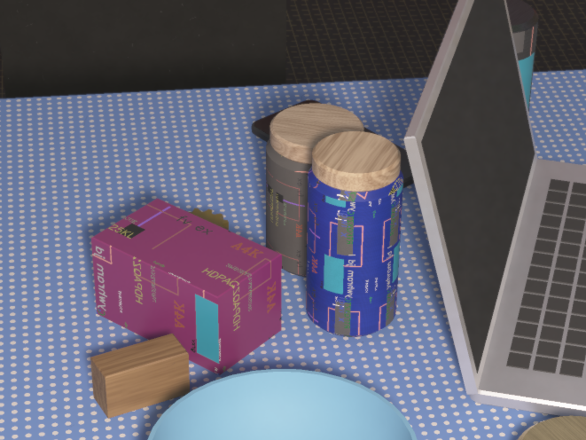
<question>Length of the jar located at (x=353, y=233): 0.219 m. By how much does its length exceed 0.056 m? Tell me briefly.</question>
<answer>That comes to 0.163 m.</answer>
